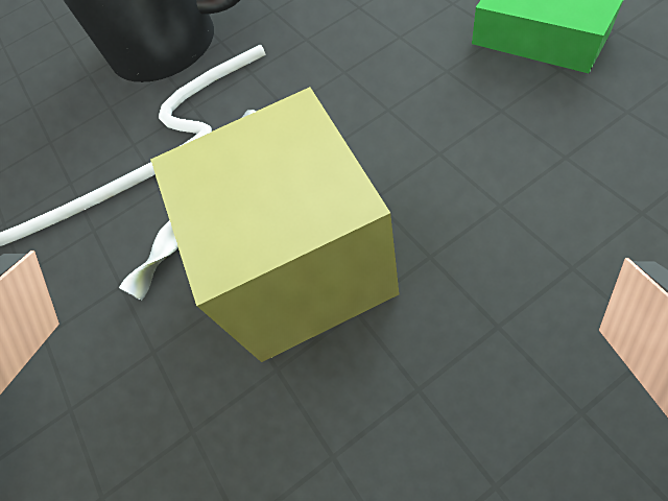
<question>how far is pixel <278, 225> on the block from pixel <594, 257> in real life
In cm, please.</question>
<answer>12.3 cm.</answer>
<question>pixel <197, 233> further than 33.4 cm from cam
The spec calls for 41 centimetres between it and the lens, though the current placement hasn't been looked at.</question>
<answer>No.</answer>
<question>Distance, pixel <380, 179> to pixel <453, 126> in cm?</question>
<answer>4.4 cm.</answer>
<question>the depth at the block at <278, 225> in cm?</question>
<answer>13.5 cm.</answer>
